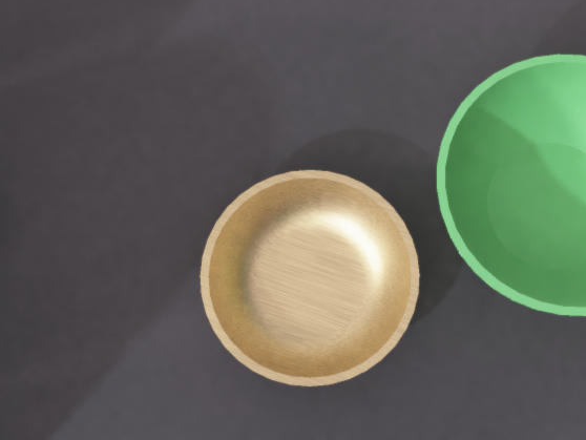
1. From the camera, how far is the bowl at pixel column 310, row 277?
approx. 41.7 cm
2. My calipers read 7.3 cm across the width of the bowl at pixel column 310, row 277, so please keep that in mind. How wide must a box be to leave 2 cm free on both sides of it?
11.3 cm
